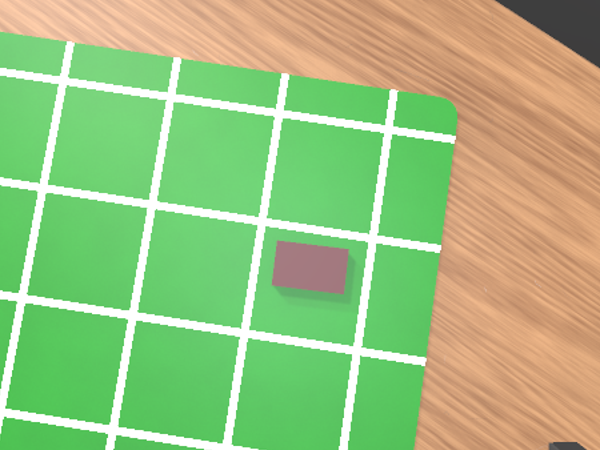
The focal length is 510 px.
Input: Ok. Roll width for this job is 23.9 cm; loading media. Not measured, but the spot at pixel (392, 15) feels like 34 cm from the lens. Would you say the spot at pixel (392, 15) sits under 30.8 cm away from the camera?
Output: yes
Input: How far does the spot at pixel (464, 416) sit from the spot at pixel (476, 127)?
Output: 13.3 cm
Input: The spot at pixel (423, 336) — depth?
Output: 23.3 cm
